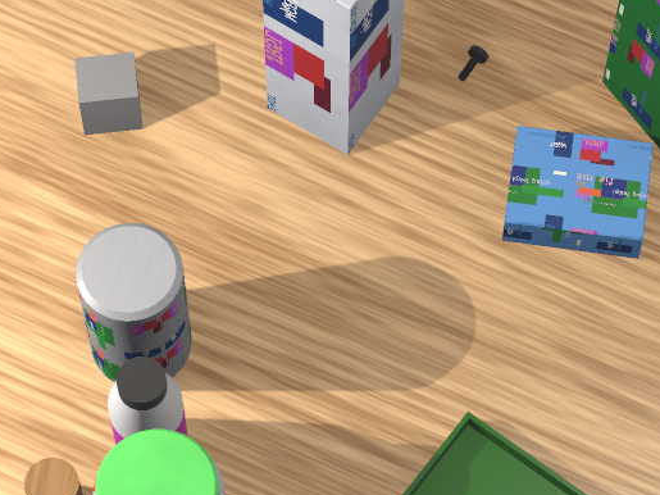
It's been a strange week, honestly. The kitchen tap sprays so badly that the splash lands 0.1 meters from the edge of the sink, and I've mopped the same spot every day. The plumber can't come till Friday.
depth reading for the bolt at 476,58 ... 1.8 meters
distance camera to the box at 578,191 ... 1.7 meters
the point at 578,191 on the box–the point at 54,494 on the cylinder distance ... 0.4 meters
